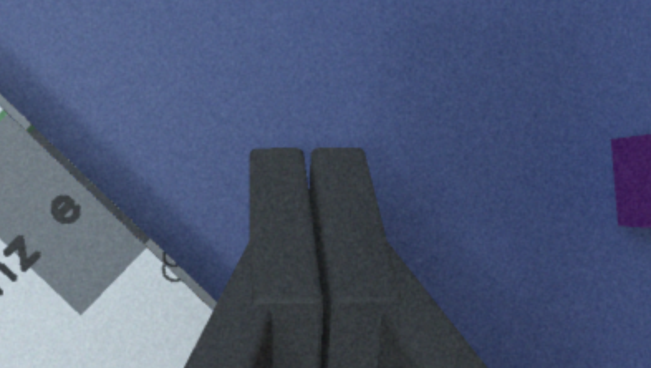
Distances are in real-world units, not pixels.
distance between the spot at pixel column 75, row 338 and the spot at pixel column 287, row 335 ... 4.6 cm
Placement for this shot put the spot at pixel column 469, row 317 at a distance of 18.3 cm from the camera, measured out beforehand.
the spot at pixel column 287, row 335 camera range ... 11.1 cm
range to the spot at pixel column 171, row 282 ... 14.2 cm
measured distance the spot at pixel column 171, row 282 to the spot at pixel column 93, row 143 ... 4.2 cm
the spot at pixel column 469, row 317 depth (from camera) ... 18.3 cm
